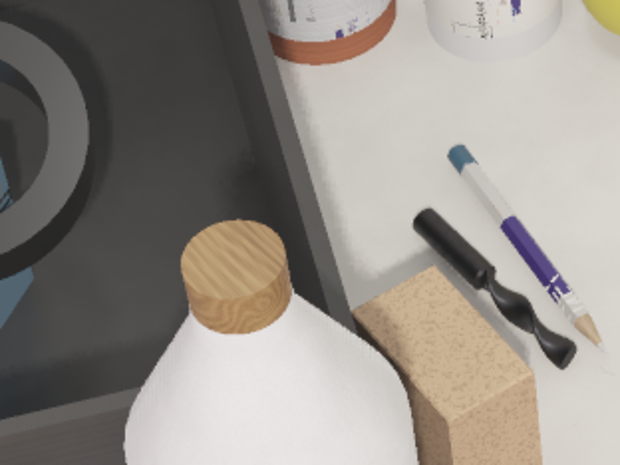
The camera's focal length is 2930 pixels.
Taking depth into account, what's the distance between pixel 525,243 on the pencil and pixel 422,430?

The vector from pixel 525,243 on the pencil to pixel 422,430 has a length of 6.4 inches.

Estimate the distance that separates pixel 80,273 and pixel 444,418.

The straight-line distance between pixel 80,273 and pixel 444,418 is 9.8 inches.

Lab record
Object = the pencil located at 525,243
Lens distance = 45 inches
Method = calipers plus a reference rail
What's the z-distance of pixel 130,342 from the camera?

The camera depth at pixel 130,342 is 44.8 inches.

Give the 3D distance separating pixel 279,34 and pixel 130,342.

Measured point to point, pixel 279,34 and pixel 130,342 are 6.5 inches apart.

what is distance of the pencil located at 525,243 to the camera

The pencil located at 525,243 is at a depth of 45 inches.

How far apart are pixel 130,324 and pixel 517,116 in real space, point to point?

Taking depth into account, pixel 130,324 and pixel 517,116 are 7.3 inches apart.

